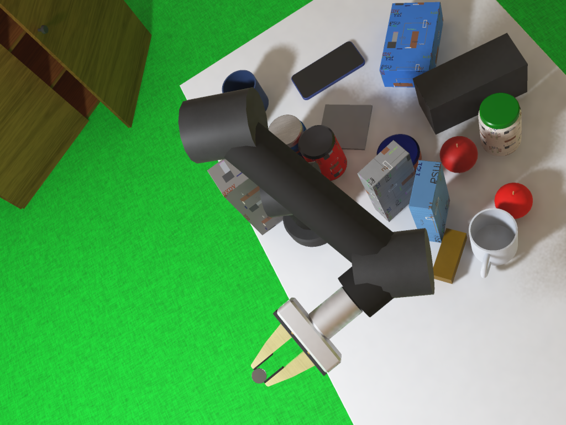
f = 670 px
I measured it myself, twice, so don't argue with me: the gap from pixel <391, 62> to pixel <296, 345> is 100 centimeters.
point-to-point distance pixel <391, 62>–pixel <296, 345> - 100 centimeters.
